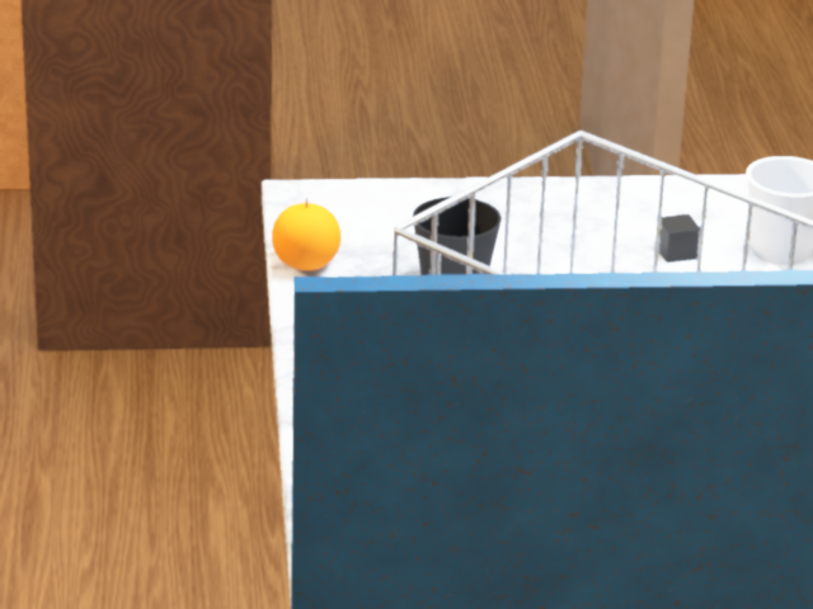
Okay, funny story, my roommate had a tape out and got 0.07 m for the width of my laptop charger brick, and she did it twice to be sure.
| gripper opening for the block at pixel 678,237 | 0.04 m |
